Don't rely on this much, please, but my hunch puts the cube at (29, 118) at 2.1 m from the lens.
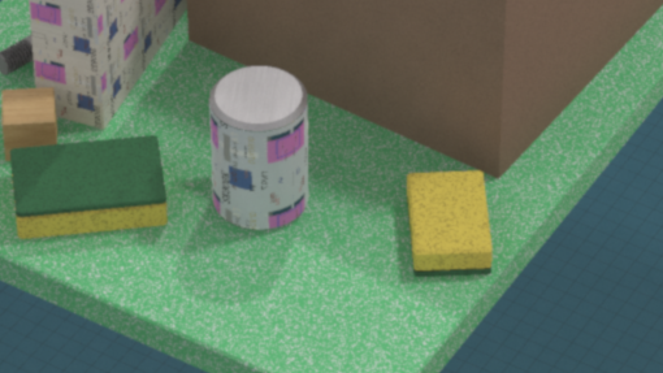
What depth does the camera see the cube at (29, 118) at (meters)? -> 2.6
